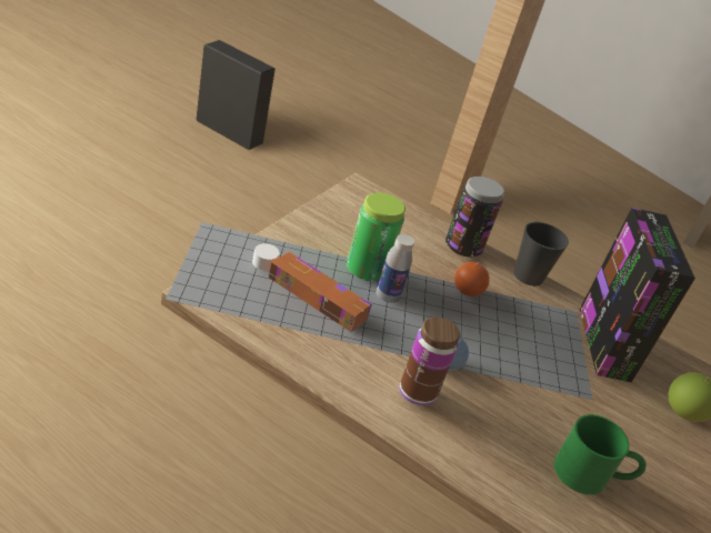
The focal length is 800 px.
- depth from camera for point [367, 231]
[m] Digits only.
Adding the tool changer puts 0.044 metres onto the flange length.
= 1.33
